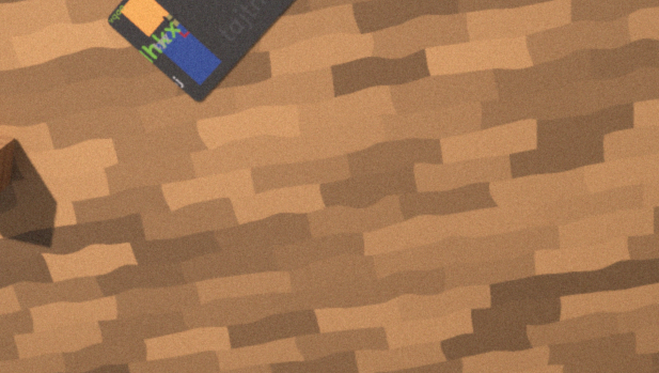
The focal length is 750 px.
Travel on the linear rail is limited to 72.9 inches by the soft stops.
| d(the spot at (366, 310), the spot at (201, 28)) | 6.3 inches. |
